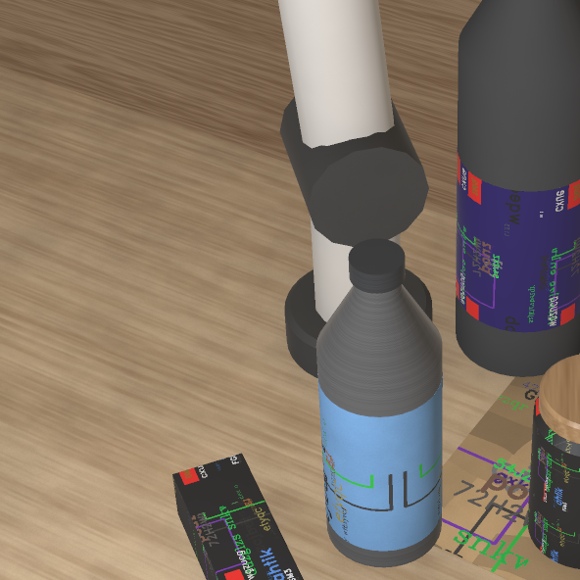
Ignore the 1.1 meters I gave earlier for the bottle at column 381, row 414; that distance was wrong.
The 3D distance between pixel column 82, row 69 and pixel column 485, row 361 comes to 2.03 meters.
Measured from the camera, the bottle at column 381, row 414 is 0.962 meters away.
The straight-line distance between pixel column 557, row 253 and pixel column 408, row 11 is 2.133 meters.
